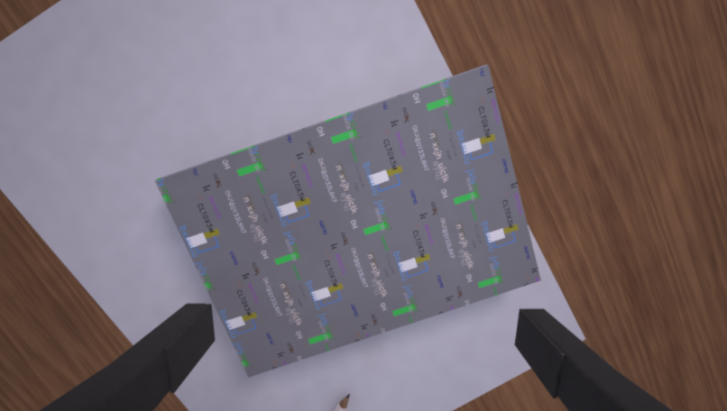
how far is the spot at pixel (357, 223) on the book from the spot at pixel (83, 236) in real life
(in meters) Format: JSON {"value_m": 0.188}
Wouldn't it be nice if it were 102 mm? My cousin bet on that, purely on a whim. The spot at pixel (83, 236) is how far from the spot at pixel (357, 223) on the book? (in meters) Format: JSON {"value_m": 0.188}
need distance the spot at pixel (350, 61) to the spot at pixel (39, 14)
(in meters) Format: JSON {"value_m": 0.187}
